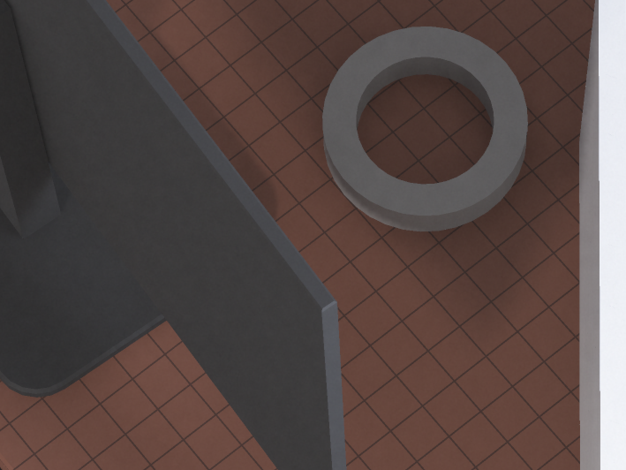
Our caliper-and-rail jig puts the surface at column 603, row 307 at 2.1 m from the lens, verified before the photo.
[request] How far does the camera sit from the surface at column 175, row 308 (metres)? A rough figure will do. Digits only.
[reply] 2.2
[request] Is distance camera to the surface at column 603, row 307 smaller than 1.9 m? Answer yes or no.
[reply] no
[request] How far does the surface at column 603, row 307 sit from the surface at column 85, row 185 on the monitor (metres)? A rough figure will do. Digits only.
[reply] 0.4
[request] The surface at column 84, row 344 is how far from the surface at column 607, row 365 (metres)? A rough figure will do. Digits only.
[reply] 0.4
